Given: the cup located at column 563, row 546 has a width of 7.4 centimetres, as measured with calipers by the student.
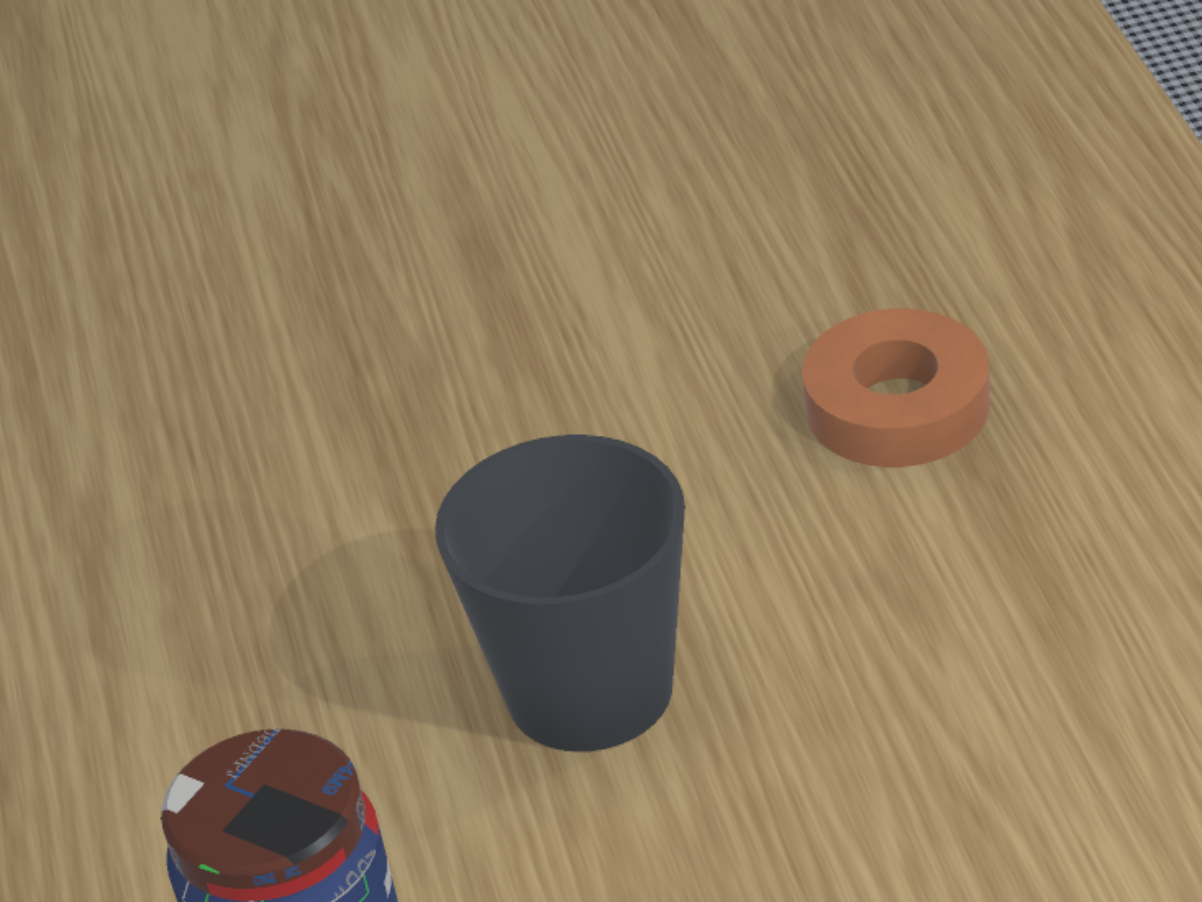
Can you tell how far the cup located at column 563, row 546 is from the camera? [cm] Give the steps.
Physical size ≈ 7.4 cm (your figure)
Opposite edges: (452, 584), (678, 599)
Size in the image = sqrt((678 - 452)^2 + (599 - 584)^2) = 226 px
Focal length ≈ 3040 px
Depth = focal length * physical size / size in the image = 3040 * 7.4 / 226 = 99.5 cm
